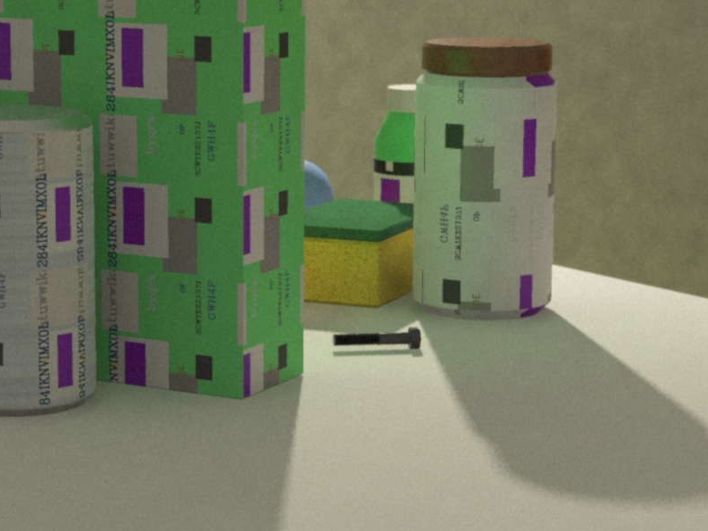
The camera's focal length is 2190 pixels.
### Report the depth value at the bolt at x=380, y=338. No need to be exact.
Around 40 inches.

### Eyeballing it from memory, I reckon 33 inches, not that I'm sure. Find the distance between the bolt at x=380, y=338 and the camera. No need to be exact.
Around 40 inches.

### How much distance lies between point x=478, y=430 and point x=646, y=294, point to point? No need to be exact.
Around 12 inches.

